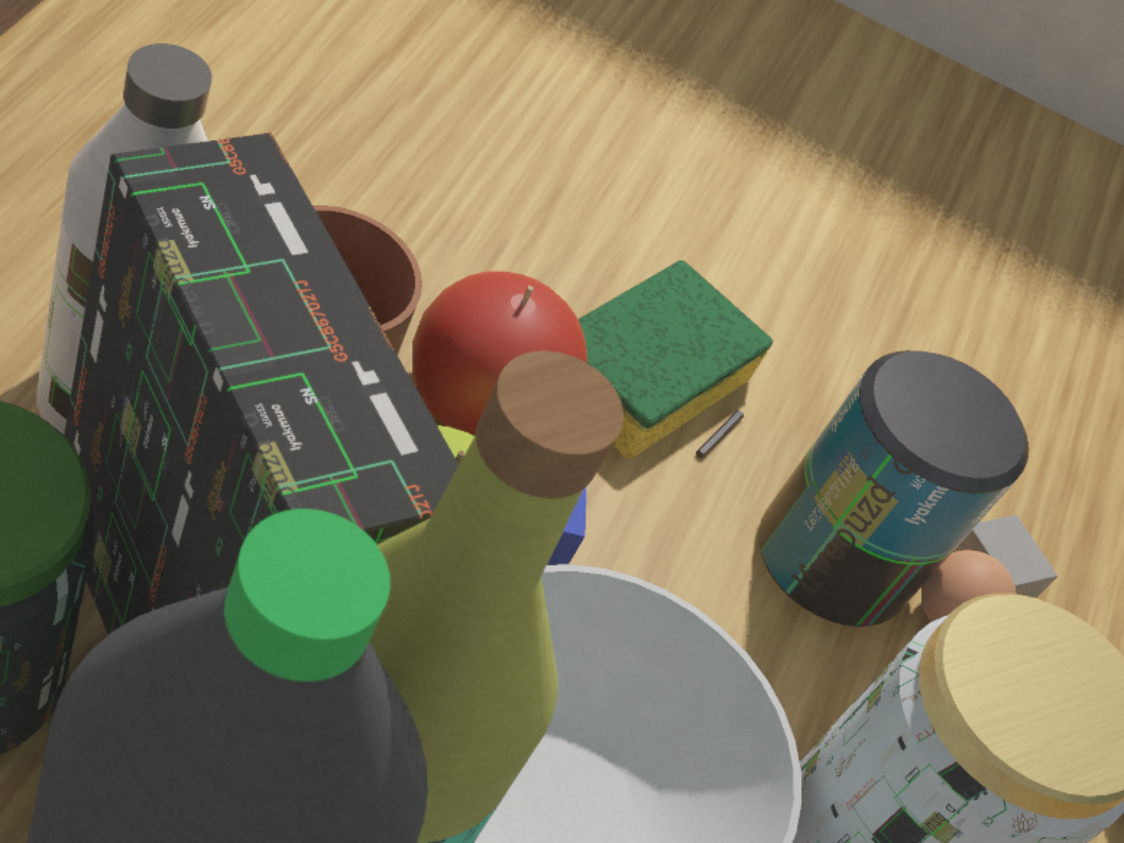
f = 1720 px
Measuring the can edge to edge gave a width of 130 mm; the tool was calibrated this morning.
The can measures 130 mm across.
